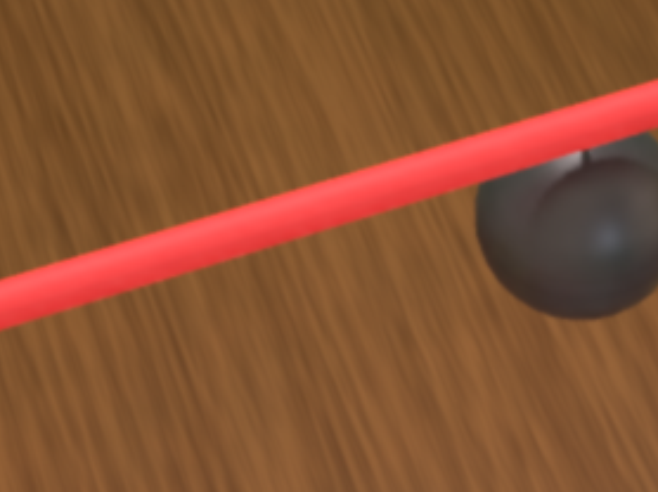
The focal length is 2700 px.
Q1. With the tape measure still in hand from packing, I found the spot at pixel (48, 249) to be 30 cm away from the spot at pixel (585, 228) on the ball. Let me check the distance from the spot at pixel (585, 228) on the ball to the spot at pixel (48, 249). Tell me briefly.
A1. 30 cm

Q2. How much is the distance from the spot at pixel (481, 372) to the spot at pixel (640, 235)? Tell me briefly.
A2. I get 24 cm.

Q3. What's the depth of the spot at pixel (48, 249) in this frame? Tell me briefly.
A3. It's 81.1 cm away.

